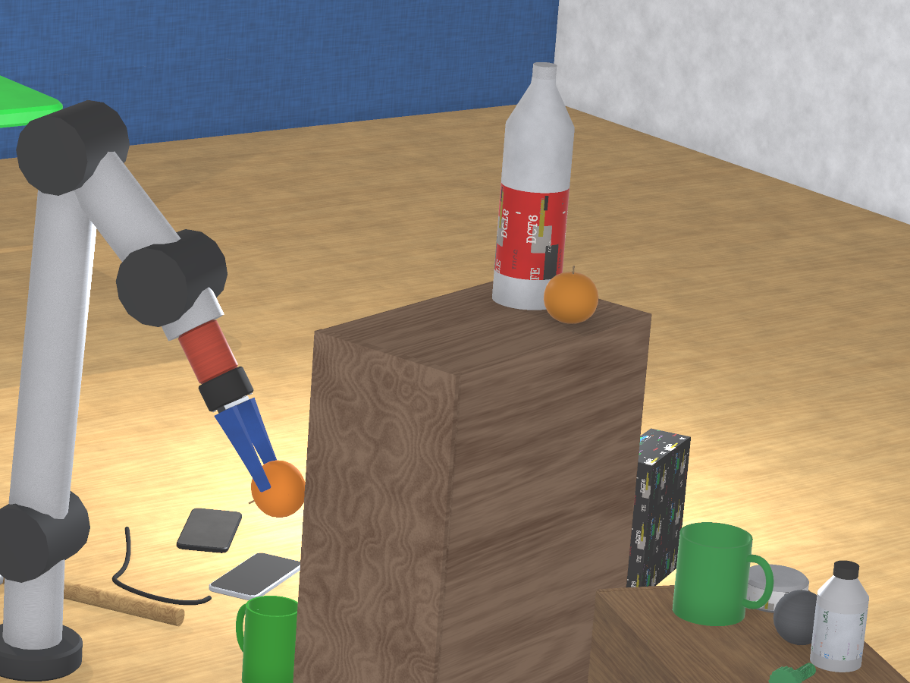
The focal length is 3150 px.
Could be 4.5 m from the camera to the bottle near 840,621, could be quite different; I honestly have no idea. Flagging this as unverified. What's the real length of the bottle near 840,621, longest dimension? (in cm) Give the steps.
Distance from the camera ≈ 374.3 cm
Opposite edges: (834, 670), (847, 560)
Span in pixels = √((847 - 834)² + (670 - 560)²) = 111 px
True span = distance from the camera × span in pixels / focal length = 374.3 × 111 / 3150 = 13.2 cm
